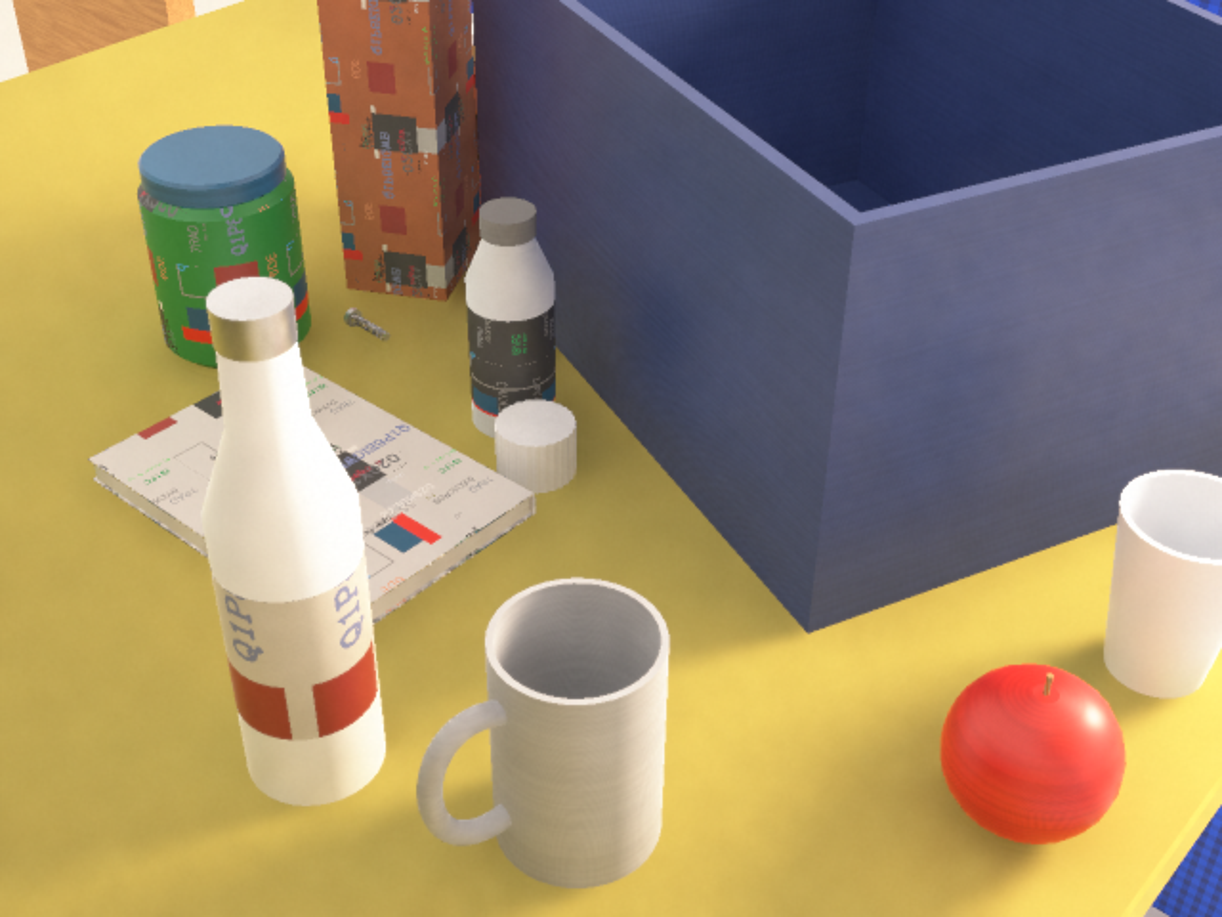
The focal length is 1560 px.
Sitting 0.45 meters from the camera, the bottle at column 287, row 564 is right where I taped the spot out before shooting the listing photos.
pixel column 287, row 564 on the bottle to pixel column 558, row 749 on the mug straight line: 0.09 meters.
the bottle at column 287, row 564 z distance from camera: 0.45 meters.
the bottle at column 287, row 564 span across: 0.04 meters.
